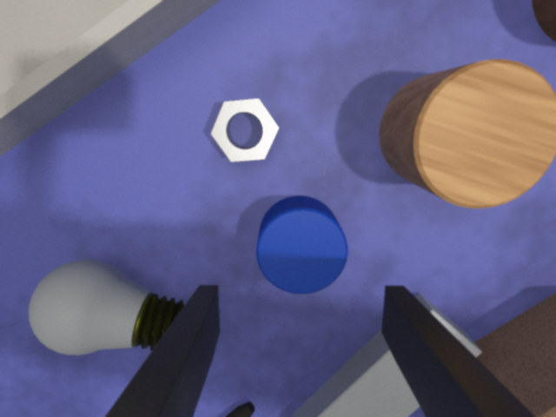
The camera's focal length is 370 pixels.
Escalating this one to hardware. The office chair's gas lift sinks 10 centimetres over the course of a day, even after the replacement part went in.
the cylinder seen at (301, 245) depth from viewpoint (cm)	16
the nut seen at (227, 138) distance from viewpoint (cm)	16
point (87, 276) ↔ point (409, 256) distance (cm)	15
